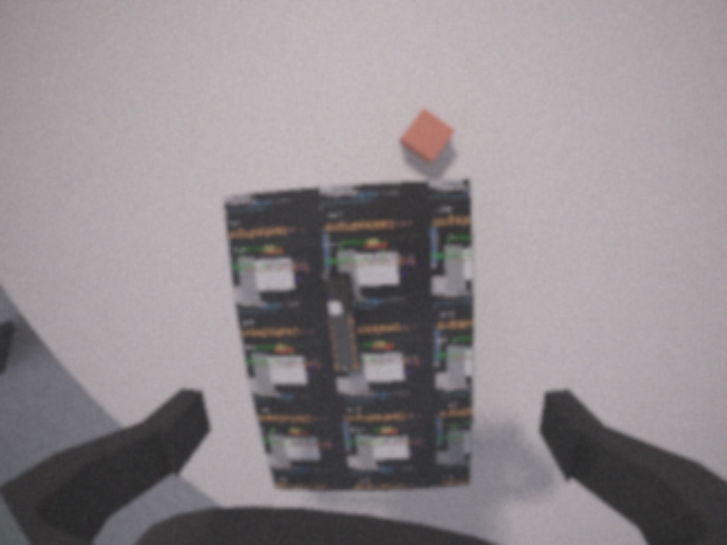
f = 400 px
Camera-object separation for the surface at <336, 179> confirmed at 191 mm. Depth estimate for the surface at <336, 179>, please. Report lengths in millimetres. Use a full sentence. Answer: Along the camera's viewing axis, the surface at <336, 179> is 191 mm out.
